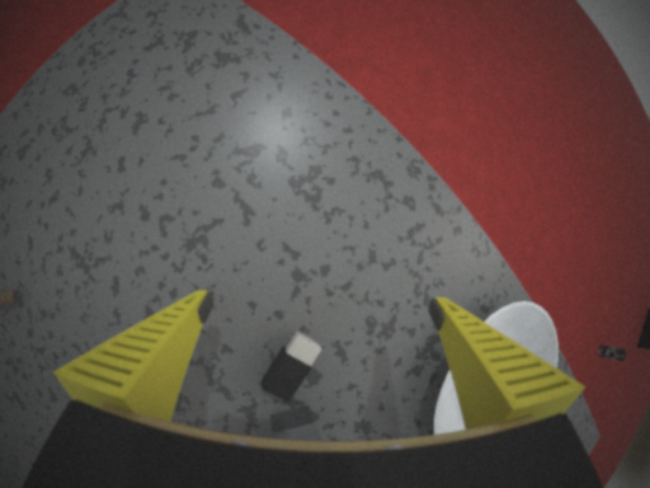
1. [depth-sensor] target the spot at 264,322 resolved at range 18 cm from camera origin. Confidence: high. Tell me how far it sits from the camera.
18 cm
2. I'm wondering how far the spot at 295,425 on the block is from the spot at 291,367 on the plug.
~3.9 cm
